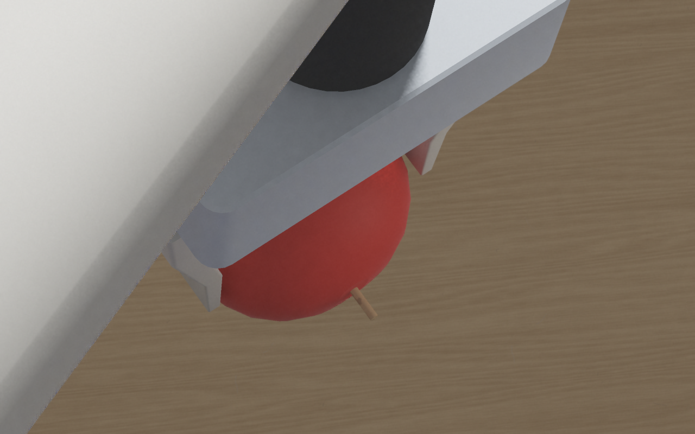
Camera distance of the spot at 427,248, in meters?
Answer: The camera is separated from the spot at 427,248 by 2.18 m.
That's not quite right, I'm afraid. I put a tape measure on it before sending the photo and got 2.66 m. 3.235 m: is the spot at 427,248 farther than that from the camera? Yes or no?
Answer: No.
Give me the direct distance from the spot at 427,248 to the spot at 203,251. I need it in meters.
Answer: The straight-line distance between the spot at 427,248 and the spot at 203,251 is 1.893 m.
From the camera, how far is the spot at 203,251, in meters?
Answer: The spot at 203,251 is at a depth of 0.771 m.
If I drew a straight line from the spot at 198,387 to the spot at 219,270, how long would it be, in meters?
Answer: The 3D distance between the spot at 198,387 and the spot at 219,270 comes to 1.656 m.
